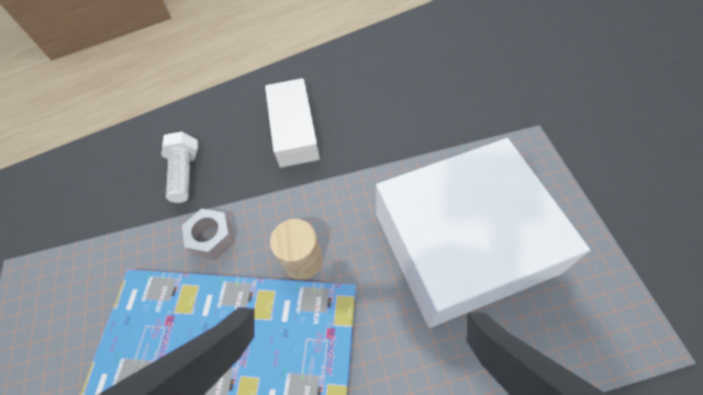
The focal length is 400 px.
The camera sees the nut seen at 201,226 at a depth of 36.7 centimetres.
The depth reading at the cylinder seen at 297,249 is 31 centimetres.
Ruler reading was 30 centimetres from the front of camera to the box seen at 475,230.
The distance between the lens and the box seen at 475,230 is 30 centimetres.
